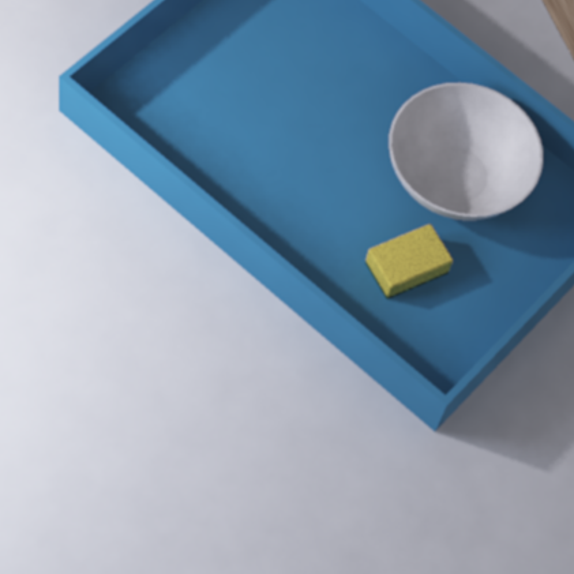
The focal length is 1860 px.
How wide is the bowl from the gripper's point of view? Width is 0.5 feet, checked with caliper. 0.5 feet.
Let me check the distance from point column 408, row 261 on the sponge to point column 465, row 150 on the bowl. 0.5 feet.
